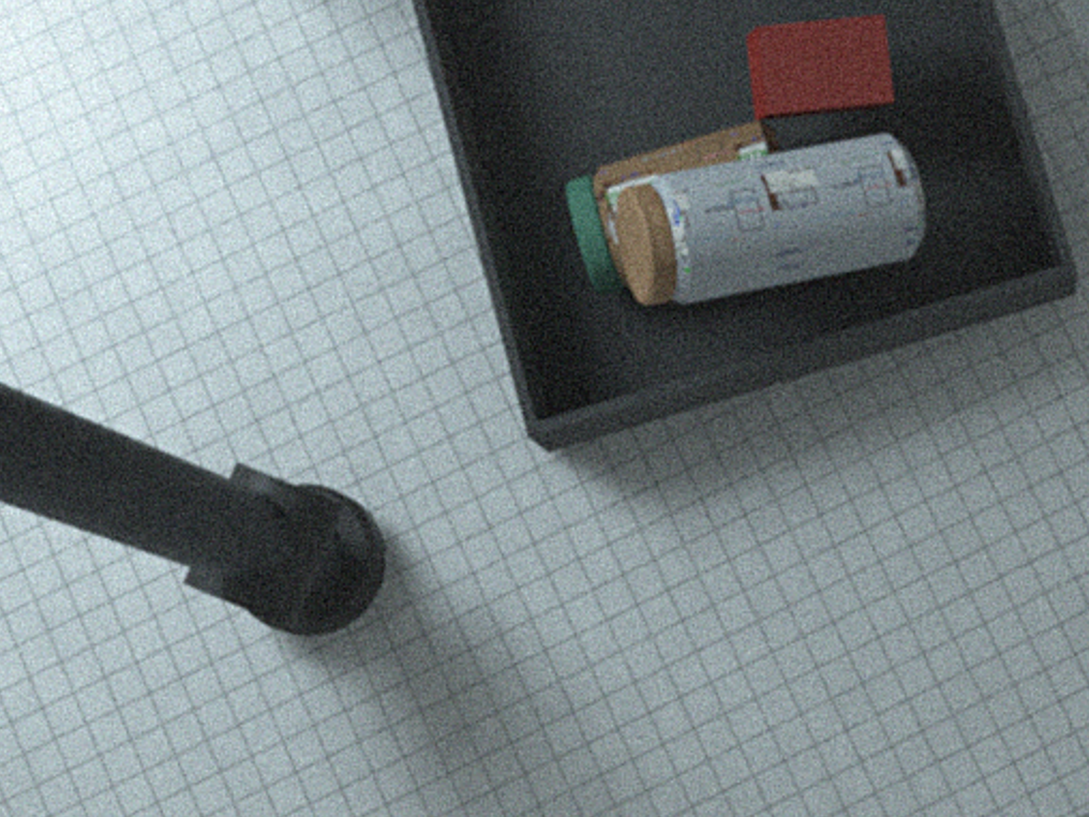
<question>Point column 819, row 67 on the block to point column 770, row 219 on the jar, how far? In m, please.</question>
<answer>approx. 0.1 metres</answer>
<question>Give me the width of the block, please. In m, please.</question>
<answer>approx. 0.05 metres</answer>
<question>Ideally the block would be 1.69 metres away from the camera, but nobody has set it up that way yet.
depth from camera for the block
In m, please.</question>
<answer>approx. 1.74 metres</answer>
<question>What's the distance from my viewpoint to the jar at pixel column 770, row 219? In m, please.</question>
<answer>approx. 1.69 metres</answer>
